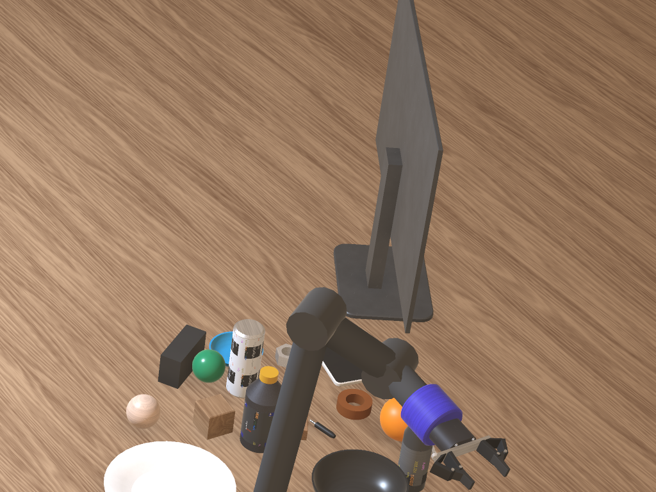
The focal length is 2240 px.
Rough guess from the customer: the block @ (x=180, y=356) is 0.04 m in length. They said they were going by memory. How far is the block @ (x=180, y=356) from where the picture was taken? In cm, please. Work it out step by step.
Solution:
Actual span ≈ 11.2 cm
Opposite edges: (165, 384), (195, 328)
Span in the image = √((195 - 165)² + (384 - 328)²) = 64 px
Depth = focal length × actual span / span in the image = 2240 × 11.2 / 64 = 392.0 cm
